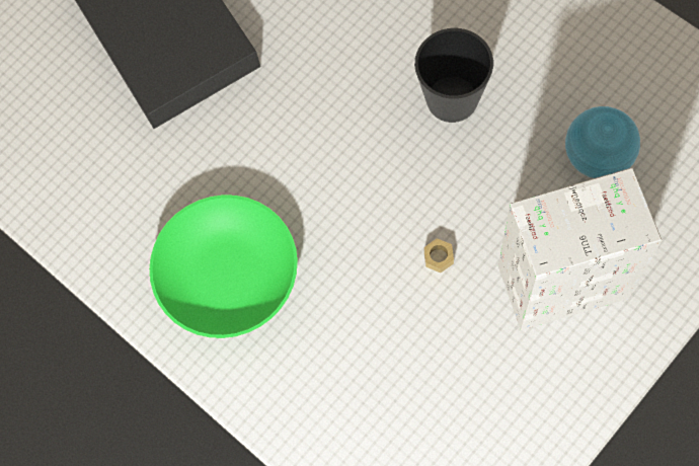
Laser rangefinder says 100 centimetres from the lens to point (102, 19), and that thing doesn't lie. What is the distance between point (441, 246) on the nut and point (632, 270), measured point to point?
approx. 15.5 centimetres
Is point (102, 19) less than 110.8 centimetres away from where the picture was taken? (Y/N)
Y
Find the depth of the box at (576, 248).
approx. 79.7 centimetres
